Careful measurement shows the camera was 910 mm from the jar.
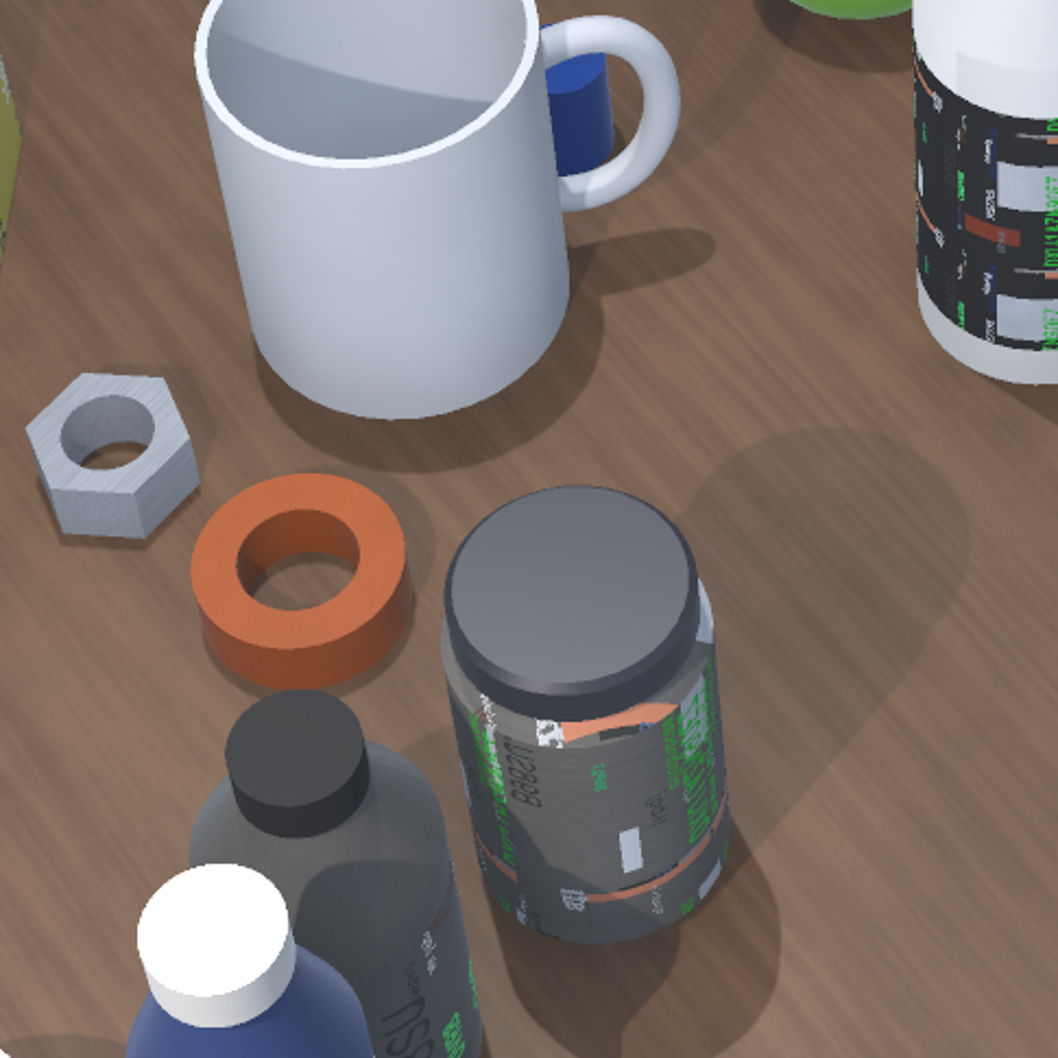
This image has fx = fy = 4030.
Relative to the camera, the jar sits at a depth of 910 mm.
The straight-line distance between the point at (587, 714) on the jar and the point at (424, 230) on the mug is 175 mm.
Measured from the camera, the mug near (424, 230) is 1039 mm away.
